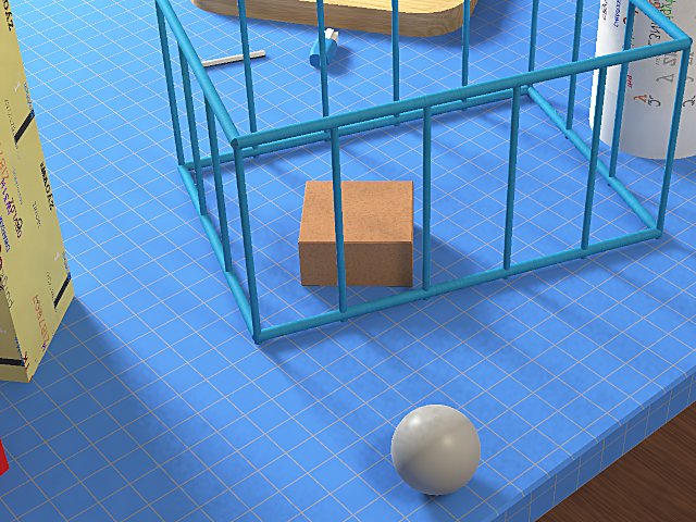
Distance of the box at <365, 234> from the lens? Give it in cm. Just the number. 71.6
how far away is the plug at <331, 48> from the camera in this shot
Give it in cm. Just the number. 92.3
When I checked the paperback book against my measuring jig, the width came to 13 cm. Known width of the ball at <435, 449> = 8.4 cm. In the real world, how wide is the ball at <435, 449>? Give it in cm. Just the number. 8.4
